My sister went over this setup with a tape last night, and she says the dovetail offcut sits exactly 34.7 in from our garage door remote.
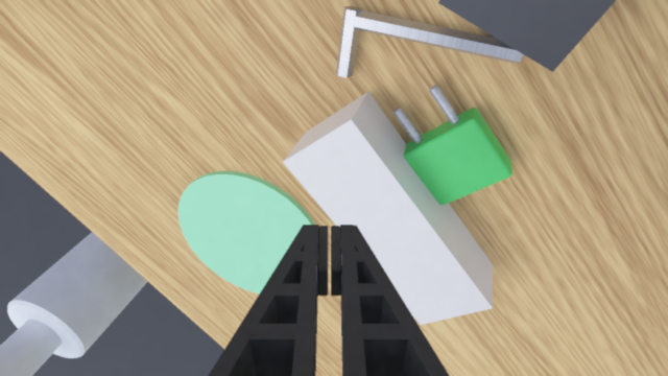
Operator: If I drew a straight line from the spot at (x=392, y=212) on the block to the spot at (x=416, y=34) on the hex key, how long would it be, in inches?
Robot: 3 in
